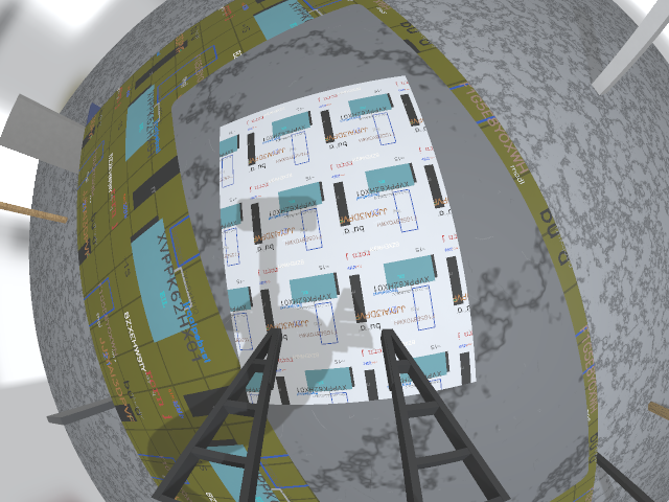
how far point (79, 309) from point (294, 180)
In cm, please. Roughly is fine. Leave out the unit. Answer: 260
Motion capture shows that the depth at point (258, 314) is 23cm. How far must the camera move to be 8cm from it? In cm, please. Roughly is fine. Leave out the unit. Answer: 15
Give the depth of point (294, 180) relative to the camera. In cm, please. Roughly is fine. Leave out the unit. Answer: 24
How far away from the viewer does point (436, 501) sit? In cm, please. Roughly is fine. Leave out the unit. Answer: 17
